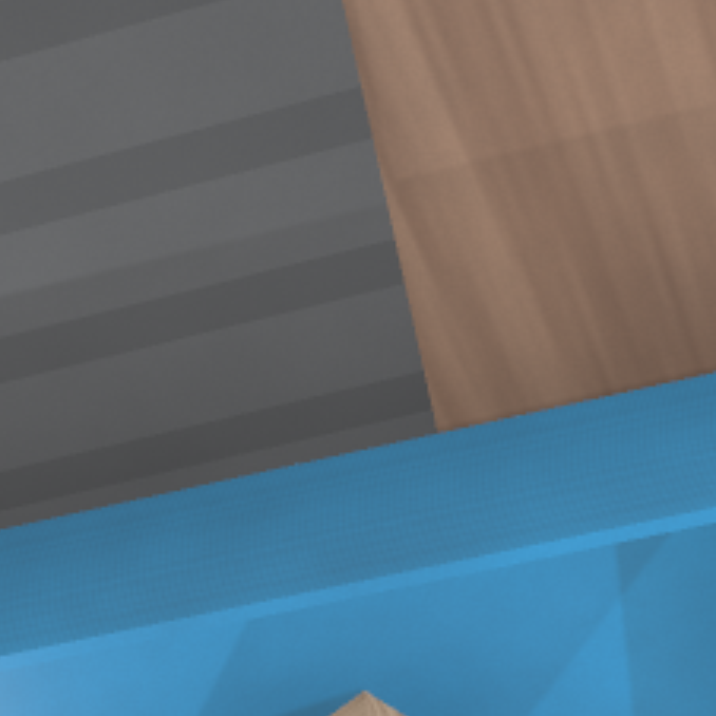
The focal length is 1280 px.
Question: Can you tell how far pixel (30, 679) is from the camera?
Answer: Roughly 0.24 metres

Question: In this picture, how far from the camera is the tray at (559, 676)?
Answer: Roughly 0.26 metres

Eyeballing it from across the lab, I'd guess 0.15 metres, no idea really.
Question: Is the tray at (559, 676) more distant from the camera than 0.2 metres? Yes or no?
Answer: Yes

